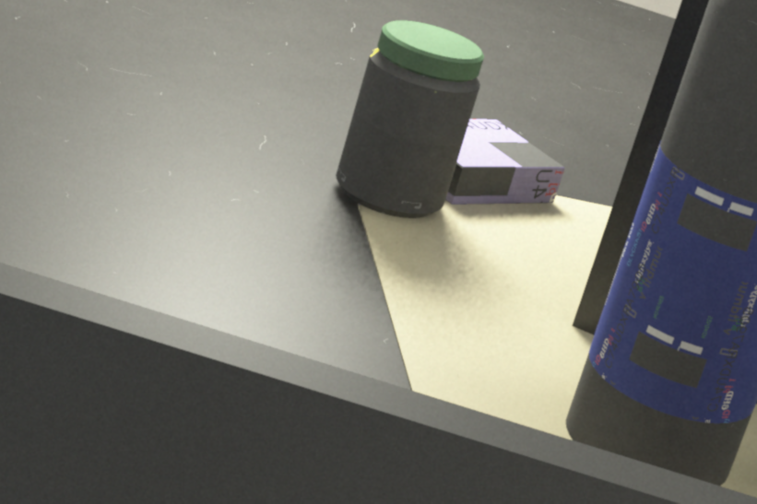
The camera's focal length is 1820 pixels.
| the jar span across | 0.068 meters |
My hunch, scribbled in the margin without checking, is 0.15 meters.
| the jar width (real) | 0.068 meters |
